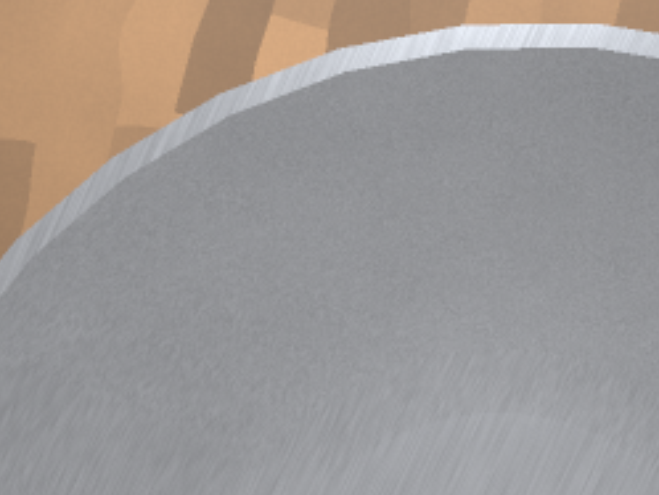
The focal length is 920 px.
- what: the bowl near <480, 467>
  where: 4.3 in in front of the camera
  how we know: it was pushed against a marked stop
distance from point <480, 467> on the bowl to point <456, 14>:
2.2 in
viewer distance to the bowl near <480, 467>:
4.3 in
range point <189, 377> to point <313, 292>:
0.7 in
